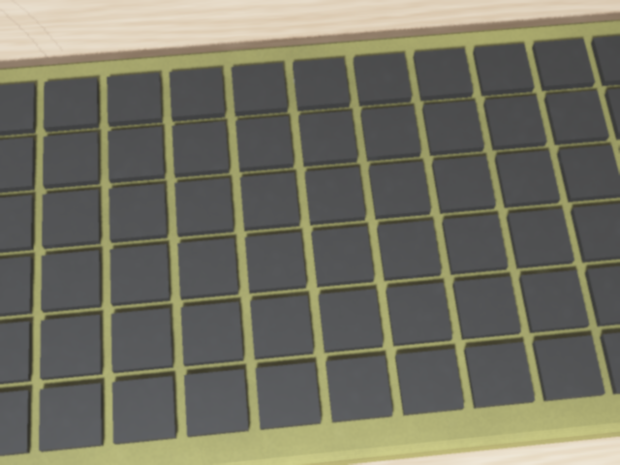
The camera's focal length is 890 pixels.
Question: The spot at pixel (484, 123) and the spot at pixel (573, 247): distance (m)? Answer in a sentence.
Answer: The Euclidean distance from the spot at pixel (484, 123) to the spot at pixel (573, 247) measures 0.046 meters.

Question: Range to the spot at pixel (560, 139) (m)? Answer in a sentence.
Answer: The scene depth at the spot at pixel (560, 139) is 0.266 meters.

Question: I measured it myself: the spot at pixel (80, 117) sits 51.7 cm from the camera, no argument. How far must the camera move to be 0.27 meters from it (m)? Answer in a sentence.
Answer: Going by the figure you gave, it's 0.247 meters.

